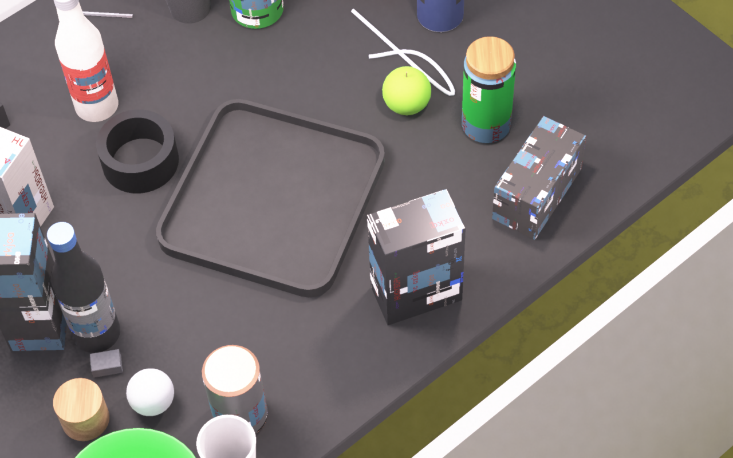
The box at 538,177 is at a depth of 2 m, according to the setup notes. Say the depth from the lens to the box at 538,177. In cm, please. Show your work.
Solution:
Distance ≈ 200.0 cm (given)
So the depth is 200.0 cm.
